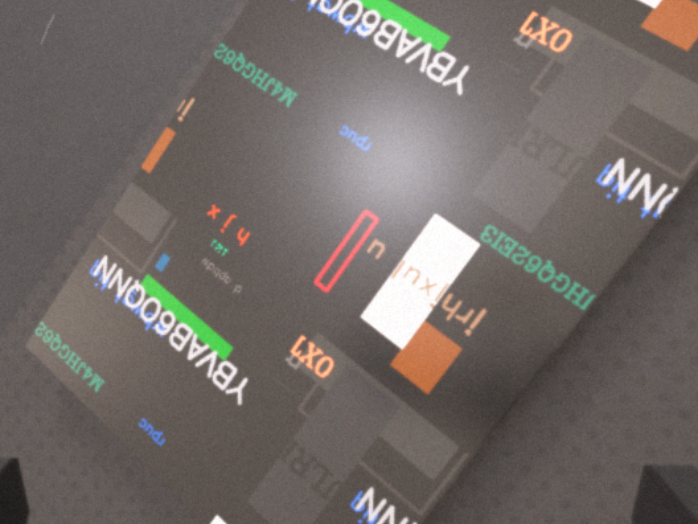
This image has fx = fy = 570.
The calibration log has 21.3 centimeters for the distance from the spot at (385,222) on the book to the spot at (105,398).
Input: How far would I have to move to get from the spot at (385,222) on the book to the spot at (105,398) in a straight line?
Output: 21.3 centimeters
